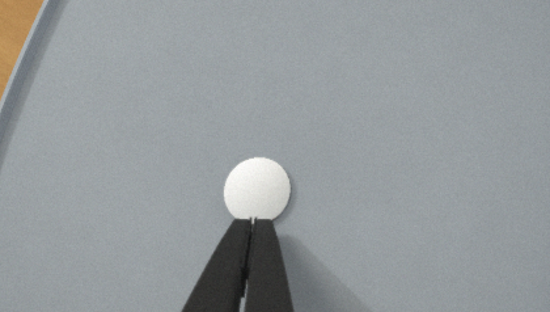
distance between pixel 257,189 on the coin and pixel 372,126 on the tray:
0.046 meters
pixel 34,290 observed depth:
0.185 meters
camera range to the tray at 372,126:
0.172 meters
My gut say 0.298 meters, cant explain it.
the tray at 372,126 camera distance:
0.172 meters
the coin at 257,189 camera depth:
0.173 meters
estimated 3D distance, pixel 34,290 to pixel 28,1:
0.158 meters
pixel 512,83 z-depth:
0.164 meters
